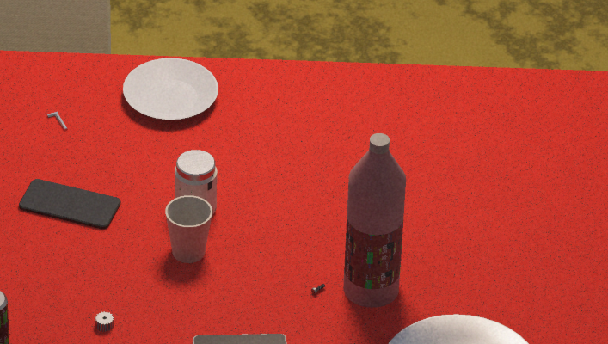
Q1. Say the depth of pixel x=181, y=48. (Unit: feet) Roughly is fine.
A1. Looks like 23 feet.

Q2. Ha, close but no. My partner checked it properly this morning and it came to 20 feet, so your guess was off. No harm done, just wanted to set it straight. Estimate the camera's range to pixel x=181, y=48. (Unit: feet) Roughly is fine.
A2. That's 20 feet.

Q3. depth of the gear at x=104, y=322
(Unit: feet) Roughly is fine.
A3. 15 feet.

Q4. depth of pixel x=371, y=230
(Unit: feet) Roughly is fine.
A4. 14 feet from the camera.

